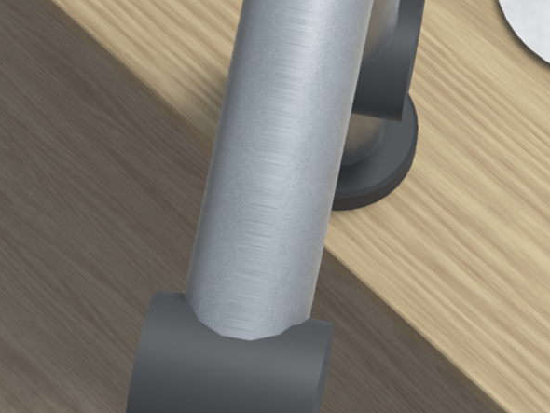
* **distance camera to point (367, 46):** 1.94 meters
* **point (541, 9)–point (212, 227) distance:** 0.76 meters
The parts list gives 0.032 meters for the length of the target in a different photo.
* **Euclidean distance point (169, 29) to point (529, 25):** 0.33 meters
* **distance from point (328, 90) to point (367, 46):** 0.39 meters
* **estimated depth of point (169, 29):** 2.24 meters
